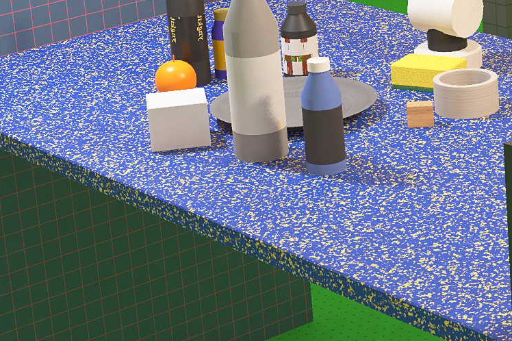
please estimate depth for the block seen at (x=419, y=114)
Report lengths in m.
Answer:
Roughly 2.65 meters.
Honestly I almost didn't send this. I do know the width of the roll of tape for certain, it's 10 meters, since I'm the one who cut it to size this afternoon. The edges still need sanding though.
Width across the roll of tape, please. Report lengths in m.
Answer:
I think there's been a mix-up: it looks like 0.09 meters, not 10 meters.
